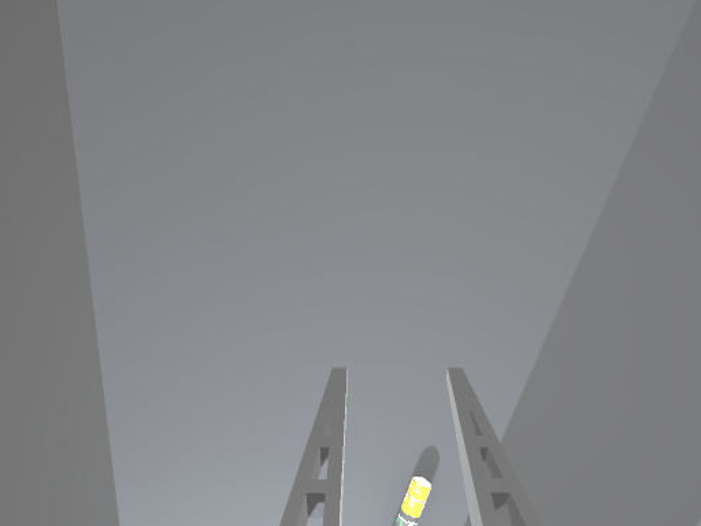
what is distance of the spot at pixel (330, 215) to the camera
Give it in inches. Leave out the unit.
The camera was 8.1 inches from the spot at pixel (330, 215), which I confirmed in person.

8.1

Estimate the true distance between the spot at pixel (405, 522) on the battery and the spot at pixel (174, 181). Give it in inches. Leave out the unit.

6.6

